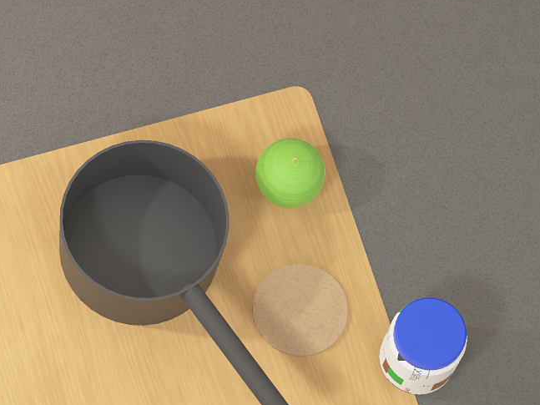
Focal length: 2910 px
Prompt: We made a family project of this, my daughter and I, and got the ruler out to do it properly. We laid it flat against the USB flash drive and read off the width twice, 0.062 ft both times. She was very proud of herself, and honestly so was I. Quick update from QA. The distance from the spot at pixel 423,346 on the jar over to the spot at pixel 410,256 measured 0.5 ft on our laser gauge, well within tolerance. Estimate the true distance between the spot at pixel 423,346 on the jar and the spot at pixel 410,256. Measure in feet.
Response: 0.5

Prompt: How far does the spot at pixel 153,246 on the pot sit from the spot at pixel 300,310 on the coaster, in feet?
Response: 0.5

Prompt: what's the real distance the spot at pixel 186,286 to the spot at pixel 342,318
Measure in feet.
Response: 0.6

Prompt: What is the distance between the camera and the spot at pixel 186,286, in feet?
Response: 9

